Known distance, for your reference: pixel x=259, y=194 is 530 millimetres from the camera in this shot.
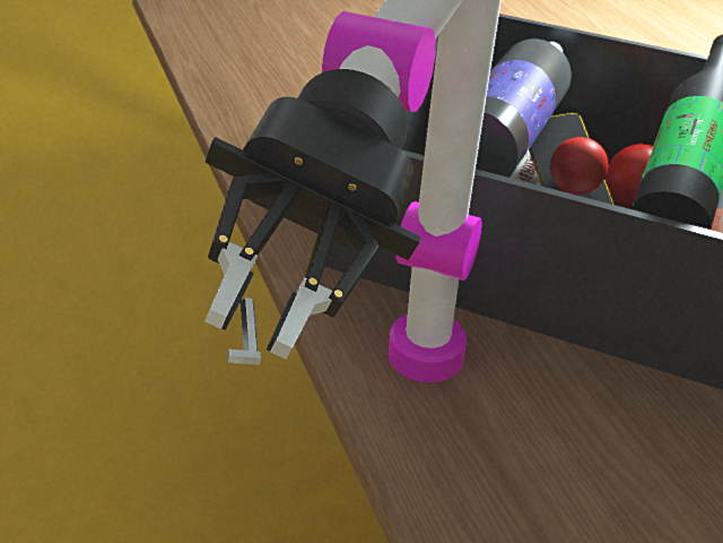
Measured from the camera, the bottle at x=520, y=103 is 964 millimetres away.
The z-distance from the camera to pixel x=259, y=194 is 530 millimetres.
